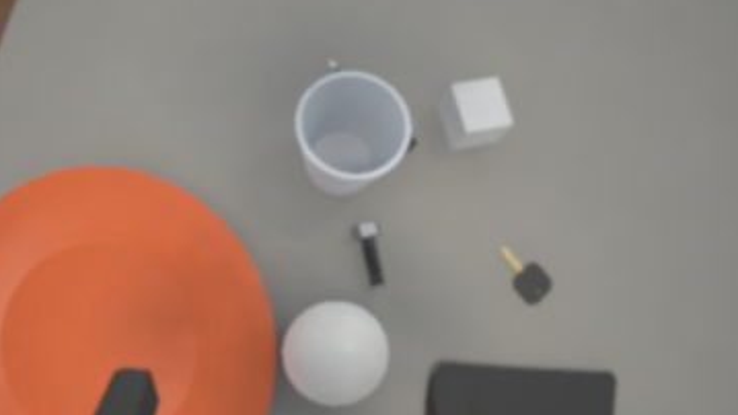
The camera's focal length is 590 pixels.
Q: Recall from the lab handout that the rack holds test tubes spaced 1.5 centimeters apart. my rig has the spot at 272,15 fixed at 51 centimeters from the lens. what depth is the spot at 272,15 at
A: Depth: 51 centimeters.
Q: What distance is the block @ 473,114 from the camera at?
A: 46.9 centimeters.
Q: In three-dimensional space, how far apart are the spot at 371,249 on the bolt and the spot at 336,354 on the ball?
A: I get 10.7 centimeters.
